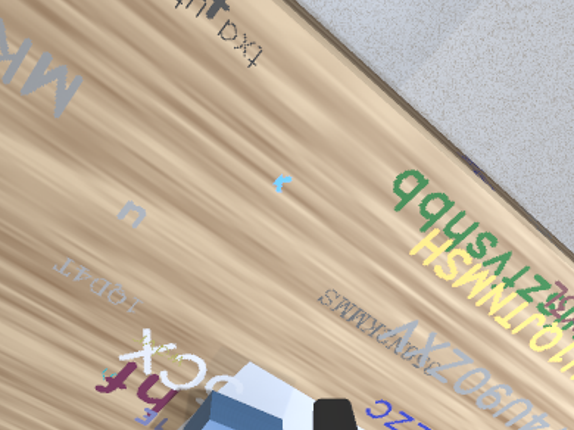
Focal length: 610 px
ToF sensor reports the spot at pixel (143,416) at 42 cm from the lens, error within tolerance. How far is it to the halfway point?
21 cm
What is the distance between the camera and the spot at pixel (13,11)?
About 29.1 cm
